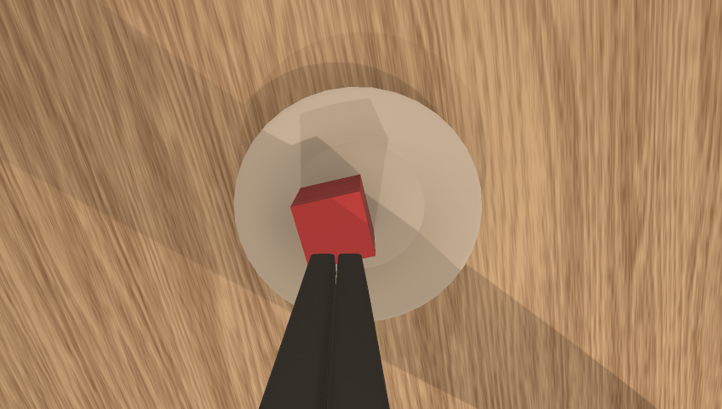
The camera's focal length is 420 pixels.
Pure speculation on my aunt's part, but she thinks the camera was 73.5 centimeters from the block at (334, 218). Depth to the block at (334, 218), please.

25 centimeters.

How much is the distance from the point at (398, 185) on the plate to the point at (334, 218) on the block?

6 centimeters.

